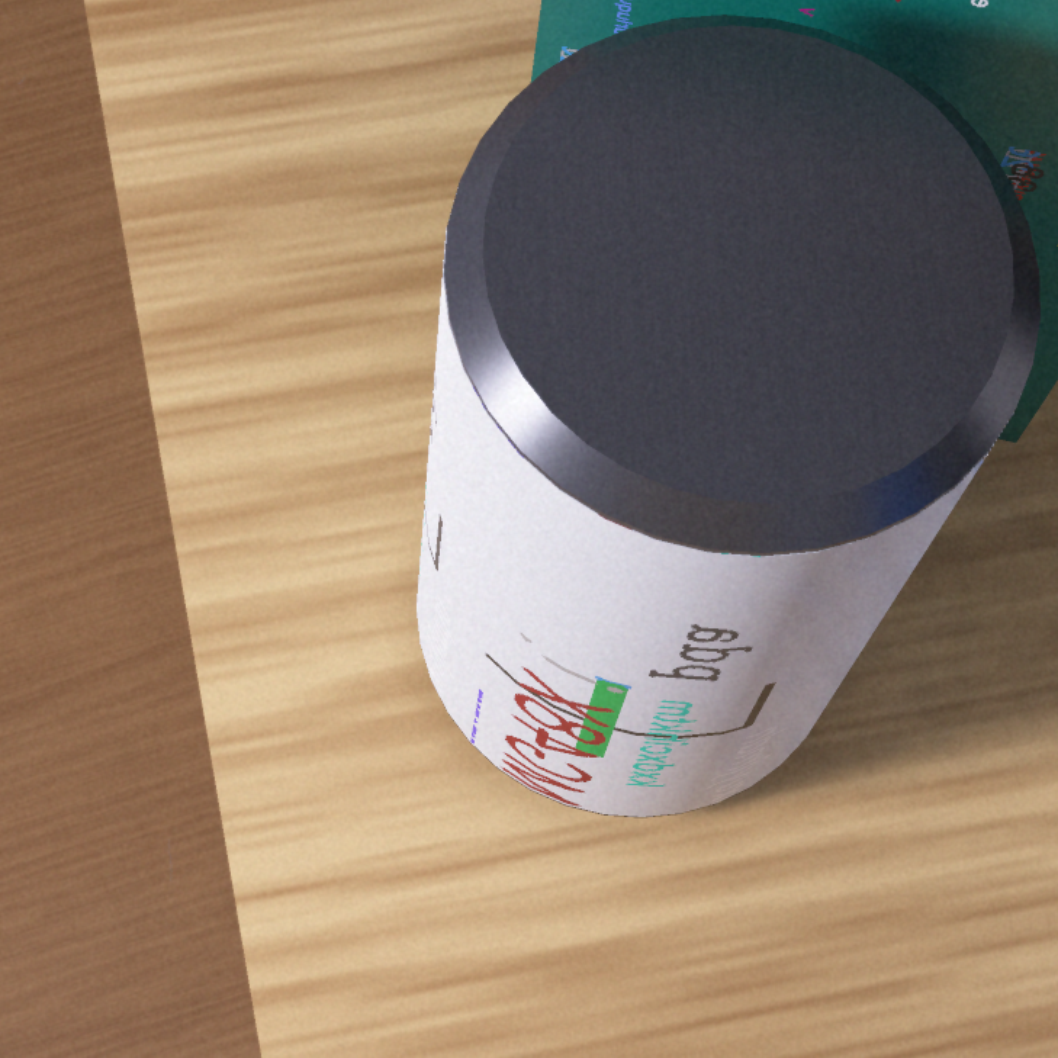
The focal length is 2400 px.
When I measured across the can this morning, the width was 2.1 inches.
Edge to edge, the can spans 2.1 inches.
